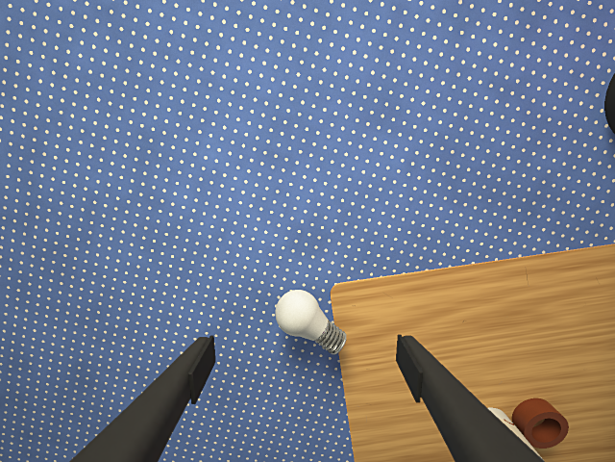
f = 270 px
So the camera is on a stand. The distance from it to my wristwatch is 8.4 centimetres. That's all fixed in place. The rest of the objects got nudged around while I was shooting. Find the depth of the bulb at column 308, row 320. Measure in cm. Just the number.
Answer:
25.4
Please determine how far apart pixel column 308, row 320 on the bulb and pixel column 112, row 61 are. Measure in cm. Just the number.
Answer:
29.9
